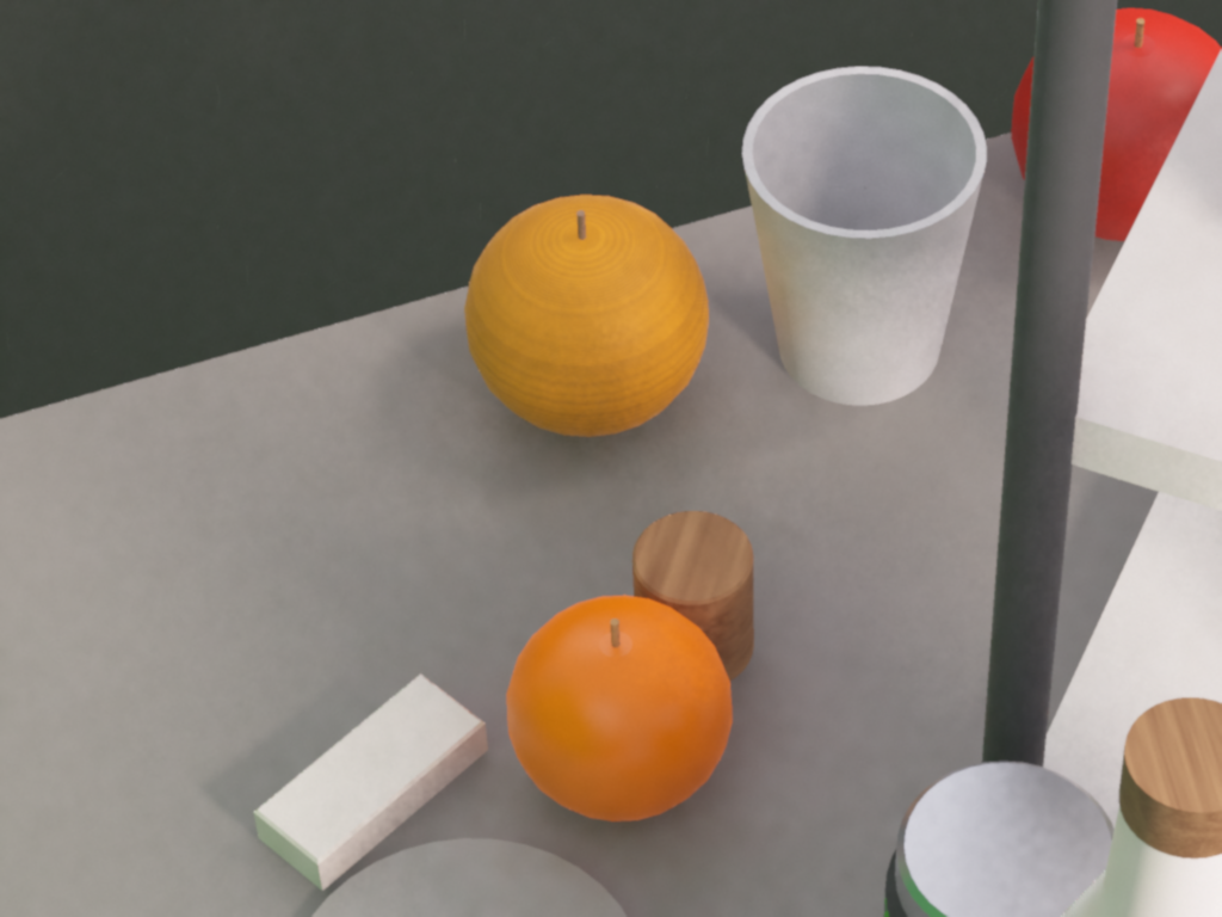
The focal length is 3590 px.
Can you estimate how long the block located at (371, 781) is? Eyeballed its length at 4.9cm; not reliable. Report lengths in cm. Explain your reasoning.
Depth ≈ 103.0 cm
Opposite edges: (282, 856), (460, 704)
Span in pixels = √((460 - 282)² + (856 - 704)²) = 234 px
Physical span = depth × span in pixels / focal length = 103.0 × 234 / 3590 = 6.7 cm
